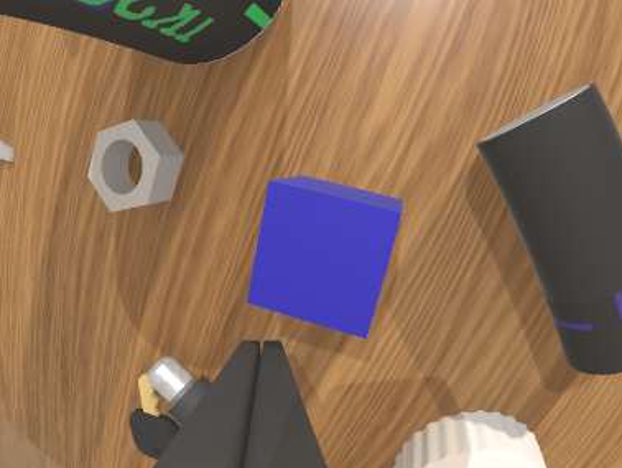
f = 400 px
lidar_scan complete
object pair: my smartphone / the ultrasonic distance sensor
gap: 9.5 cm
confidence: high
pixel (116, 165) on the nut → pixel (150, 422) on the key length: 10.1 cm
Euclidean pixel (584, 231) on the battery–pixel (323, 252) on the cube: 5.5 cm
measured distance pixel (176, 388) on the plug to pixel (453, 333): 8.9 cm
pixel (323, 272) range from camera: 8.5 cm
